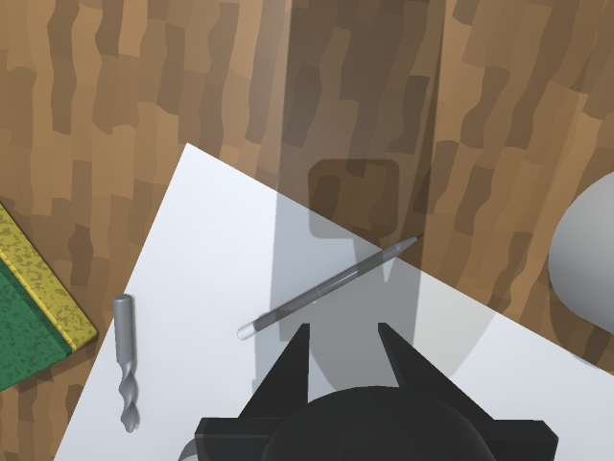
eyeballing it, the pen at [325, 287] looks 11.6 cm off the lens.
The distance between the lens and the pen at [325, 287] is 16.2 cm.
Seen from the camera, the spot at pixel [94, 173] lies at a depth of 16 cm.
